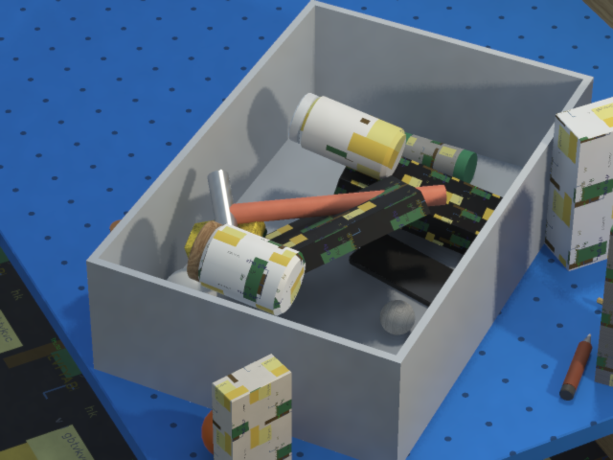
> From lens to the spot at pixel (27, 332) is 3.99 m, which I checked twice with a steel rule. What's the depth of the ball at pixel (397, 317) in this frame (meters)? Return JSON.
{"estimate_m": 2.85}
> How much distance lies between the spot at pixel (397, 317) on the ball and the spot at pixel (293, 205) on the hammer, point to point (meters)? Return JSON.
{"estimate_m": 0.18}
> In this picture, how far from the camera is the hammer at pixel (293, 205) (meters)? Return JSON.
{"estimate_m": 2.86}
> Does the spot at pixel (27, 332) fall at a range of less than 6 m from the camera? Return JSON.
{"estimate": true}
